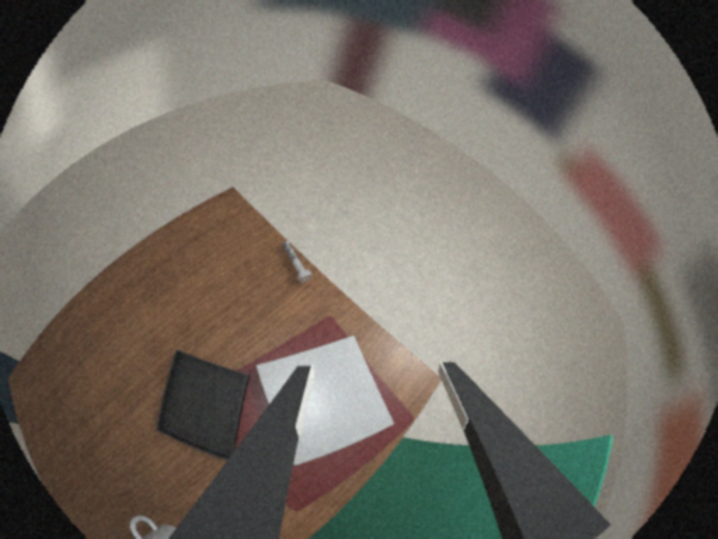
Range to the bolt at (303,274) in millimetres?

approx. 446 mm

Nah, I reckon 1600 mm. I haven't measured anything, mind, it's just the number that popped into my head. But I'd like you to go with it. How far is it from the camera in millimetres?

approx. 446 mm

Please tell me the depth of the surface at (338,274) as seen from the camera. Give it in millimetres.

approx. 1618 mm

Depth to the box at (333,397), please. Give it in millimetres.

approx. 342 mm

